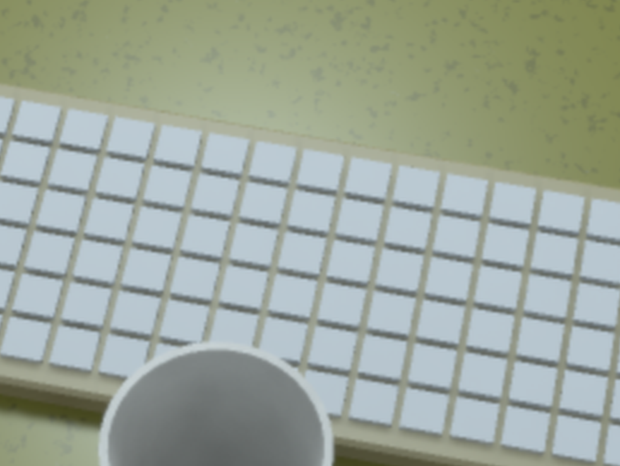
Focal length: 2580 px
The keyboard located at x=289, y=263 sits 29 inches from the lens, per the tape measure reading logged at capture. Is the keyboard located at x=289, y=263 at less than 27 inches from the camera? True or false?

false

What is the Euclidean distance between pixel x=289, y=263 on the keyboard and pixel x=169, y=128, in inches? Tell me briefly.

Straight line: 2 inches.

